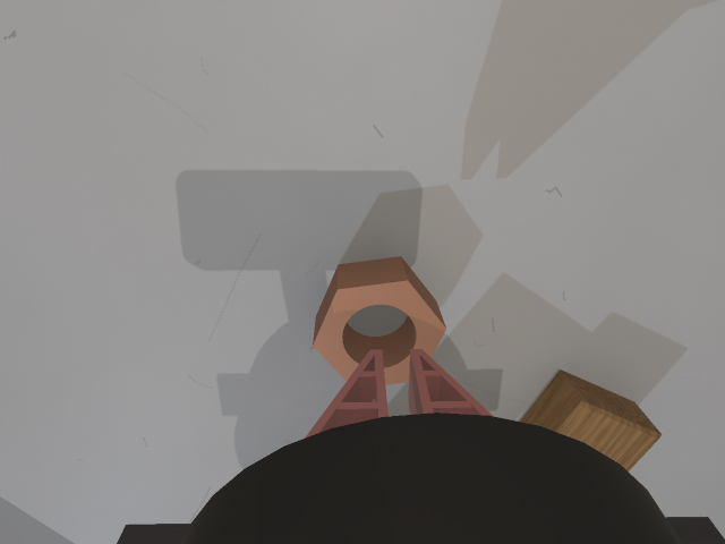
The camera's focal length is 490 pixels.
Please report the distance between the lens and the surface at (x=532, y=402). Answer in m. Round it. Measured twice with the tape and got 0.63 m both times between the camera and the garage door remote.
0.2

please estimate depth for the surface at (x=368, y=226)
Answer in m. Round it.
0.17

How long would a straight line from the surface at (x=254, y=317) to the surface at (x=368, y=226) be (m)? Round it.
0.05

